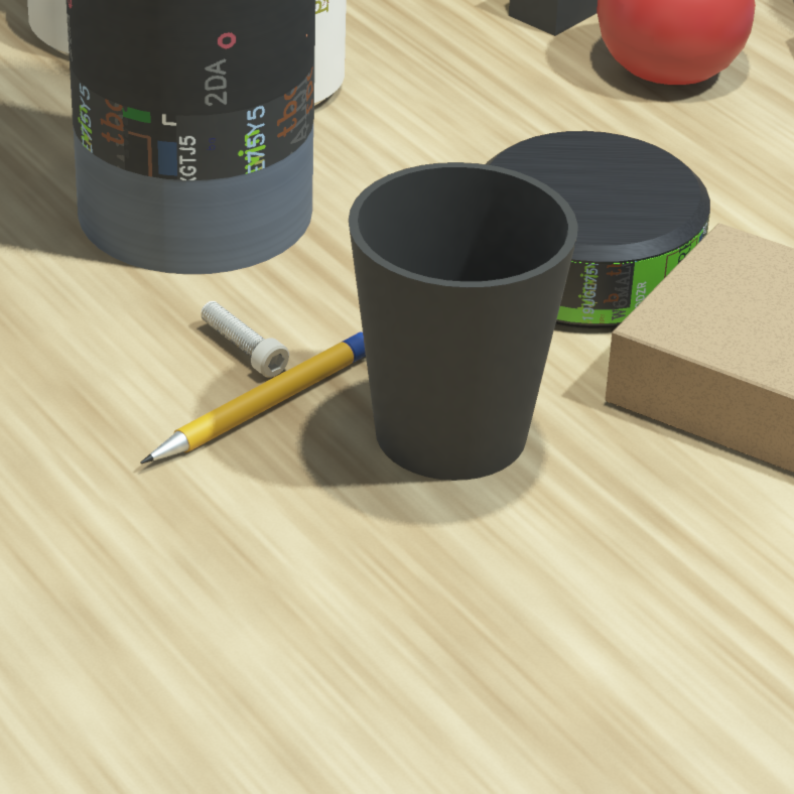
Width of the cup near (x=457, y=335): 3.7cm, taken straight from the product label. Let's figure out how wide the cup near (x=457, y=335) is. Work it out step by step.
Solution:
Physical size = 3.7 cm (your figure)
No estimate is needed, so the answer is 3.7 cm.
